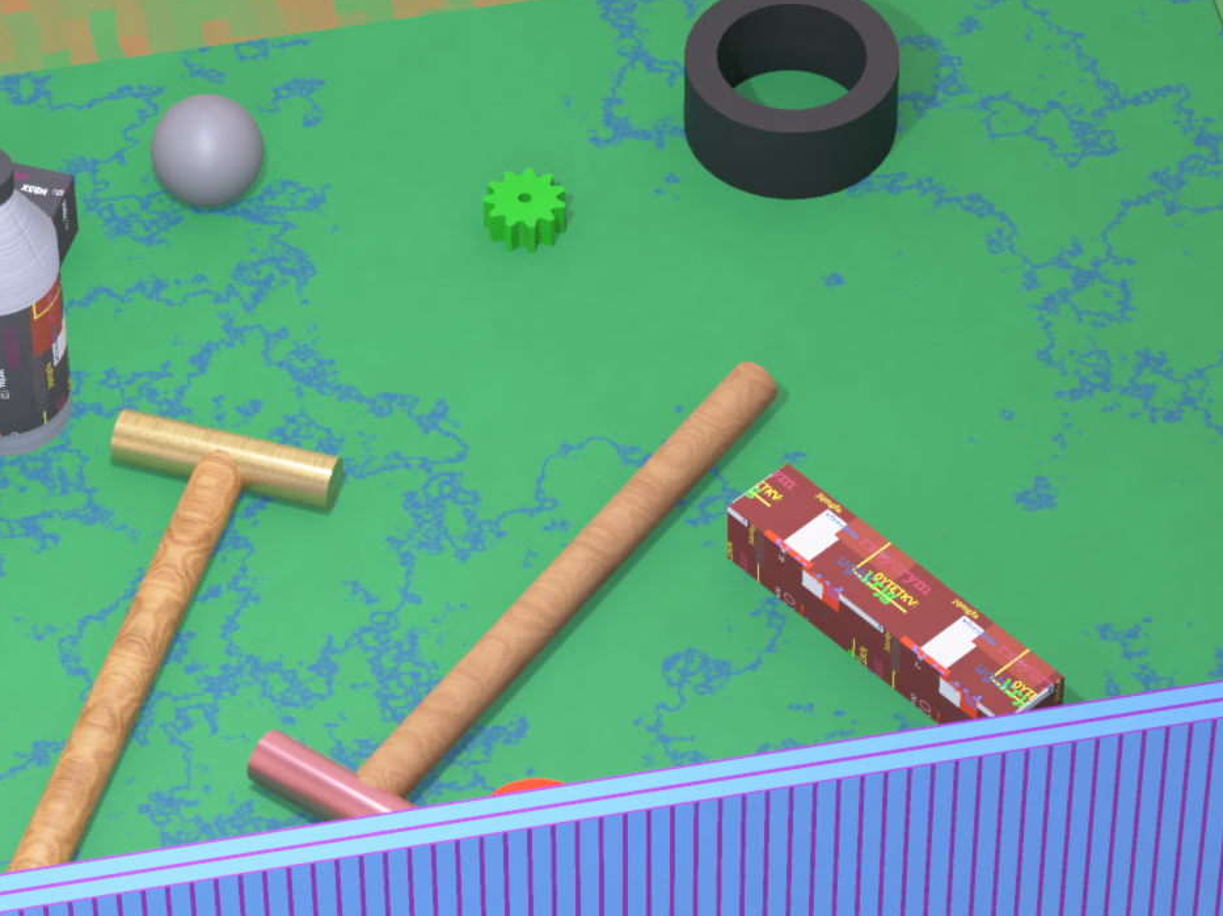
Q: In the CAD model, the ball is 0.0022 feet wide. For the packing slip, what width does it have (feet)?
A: It looks closer to 0.2 feet, so I'd double-check that 0.0022 feet.
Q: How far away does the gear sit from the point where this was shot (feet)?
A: 10.8 feet
